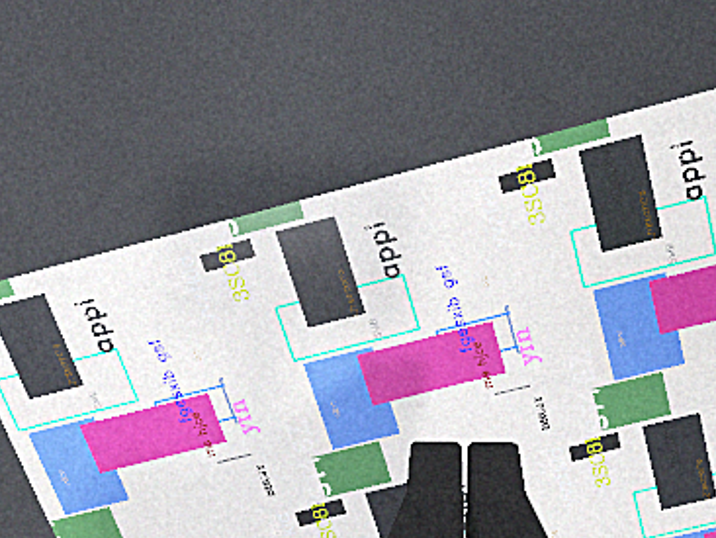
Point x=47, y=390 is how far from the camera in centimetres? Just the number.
24

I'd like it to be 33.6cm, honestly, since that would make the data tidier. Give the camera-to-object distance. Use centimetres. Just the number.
24

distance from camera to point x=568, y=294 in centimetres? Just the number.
21

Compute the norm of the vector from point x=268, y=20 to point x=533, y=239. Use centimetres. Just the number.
9.8

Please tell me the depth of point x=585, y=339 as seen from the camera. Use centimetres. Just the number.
21.4

